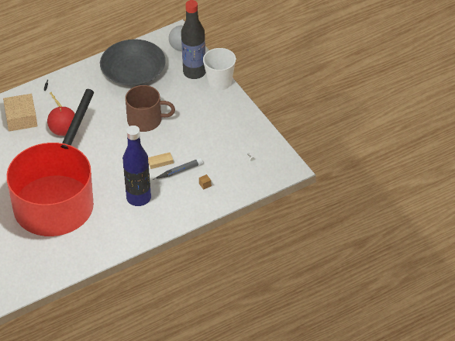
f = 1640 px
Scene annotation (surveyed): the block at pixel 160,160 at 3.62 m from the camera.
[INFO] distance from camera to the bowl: 3.86 m
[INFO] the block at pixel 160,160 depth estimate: 3.62 m
